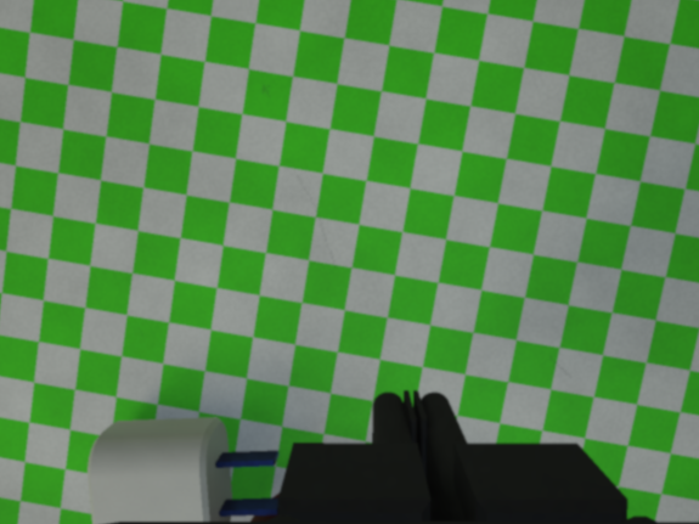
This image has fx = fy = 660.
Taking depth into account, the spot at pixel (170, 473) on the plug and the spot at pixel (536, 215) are 0.11 metres apart.
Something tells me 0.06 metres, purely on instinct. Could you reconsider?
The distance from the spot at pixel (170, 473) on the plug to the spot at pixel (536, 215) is 0.11 metres.
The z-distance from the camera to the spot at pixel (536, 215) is 0.17 metres.
